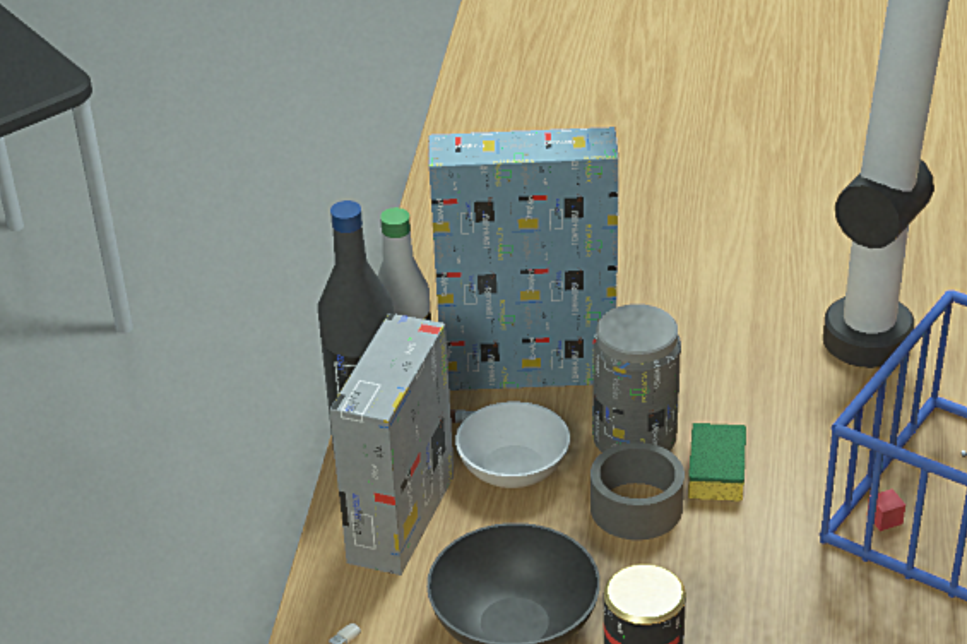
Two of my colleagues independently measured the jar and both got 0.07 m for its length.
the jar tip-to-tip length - 0.07 m
